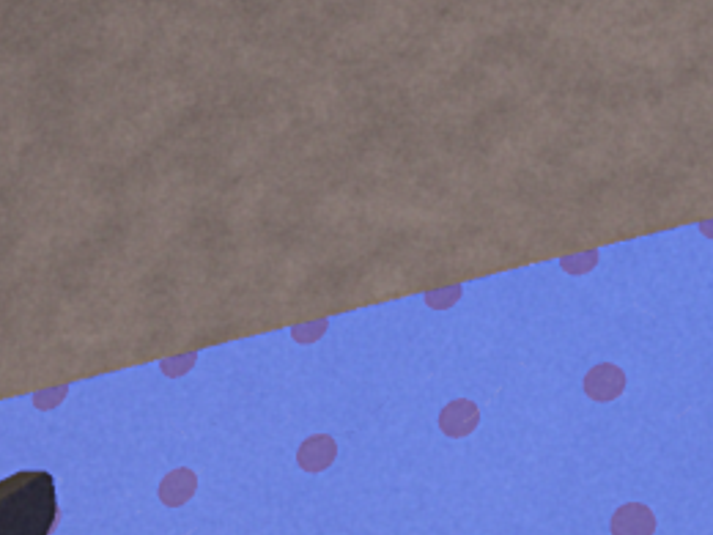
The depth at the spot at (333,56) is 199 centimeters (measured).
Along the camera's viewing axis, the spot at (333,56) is 199 centimeters out.
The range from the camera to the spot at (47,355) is 187 centimeters.
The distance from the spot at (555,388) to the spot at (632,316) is 4 centimeters.
